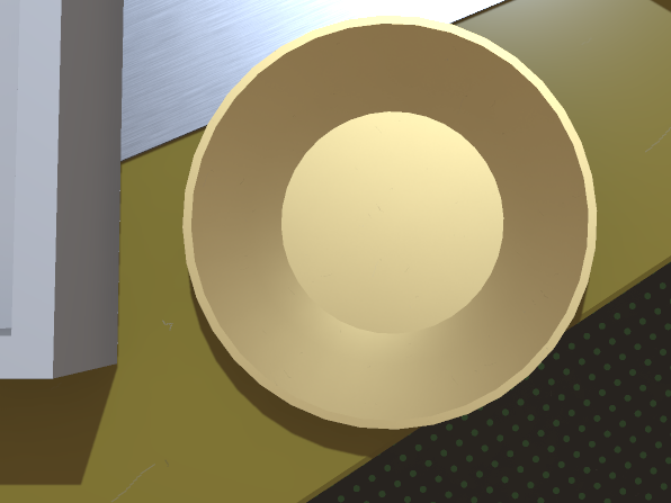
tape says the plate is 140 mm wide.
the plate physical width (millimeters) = 140
